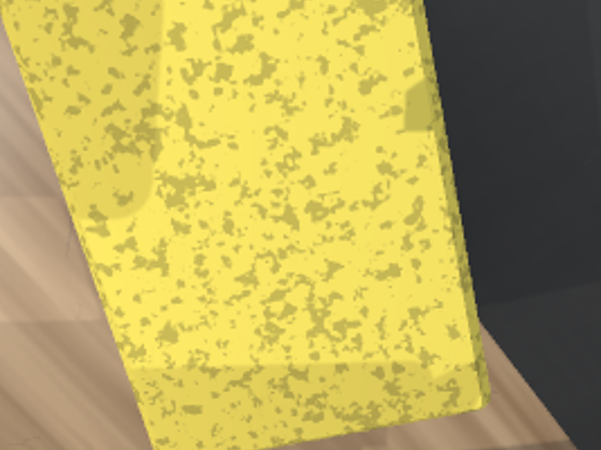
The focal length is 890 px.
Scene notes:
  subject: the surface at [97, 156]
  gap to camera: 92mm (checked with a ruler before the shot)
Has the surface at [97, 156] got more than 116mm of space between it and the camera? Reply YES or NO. NO
